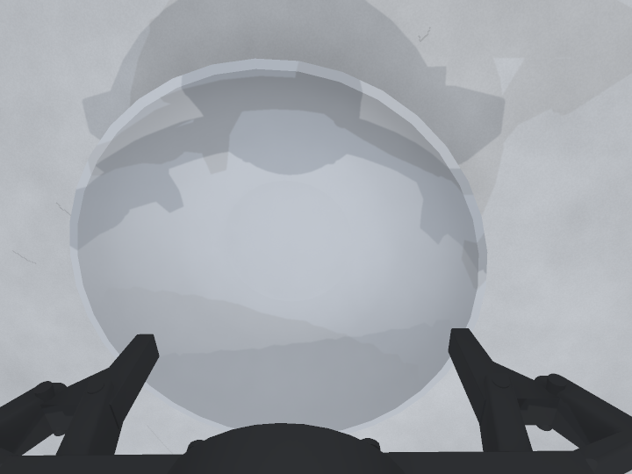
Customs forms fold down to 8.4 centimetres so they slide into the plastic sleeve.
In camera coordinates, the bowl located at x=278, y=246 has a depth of 18.7 centimetres.
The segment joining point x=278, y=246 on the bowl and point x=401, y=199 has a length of 6.3 centimetres.
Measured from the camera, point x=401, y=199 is 16.3 centimetres away.
